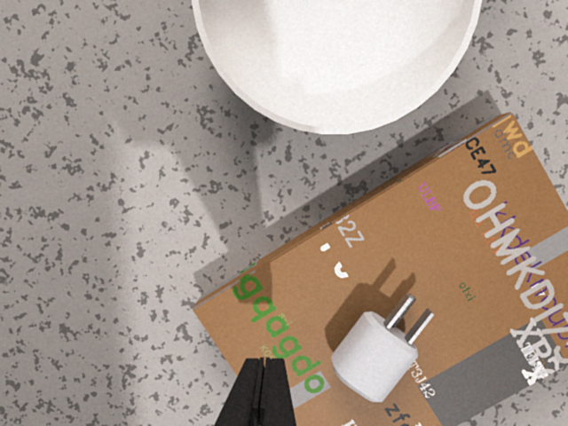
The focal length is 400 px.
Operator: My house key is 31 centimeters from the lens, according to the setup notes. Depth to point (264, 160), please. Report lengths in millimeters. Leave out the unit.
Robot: 219
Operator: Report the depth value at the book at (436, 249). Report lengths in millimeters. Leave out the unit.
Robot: 201
